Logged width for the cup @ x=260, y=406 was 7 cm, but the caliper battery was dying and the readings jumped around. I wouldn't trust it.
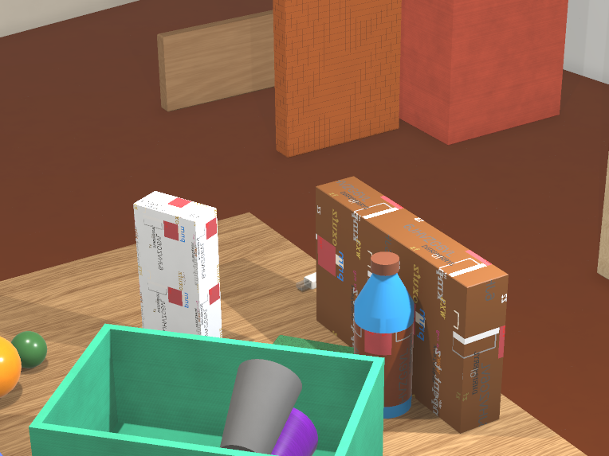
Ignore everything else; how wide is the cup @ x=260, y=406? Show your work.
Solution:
Distance from the camera ≈ 146.4 cm
Edges: (230, 400), (289, 414)
Size in the image = sqrt((289 - 230)^2 + (414 - 400)^2) = 61 px
Focal length ≈ 1520 px
Real size = distance from the camera * size in the image / focal length = 146.4 * 61 / 1520 = 5.9 cm
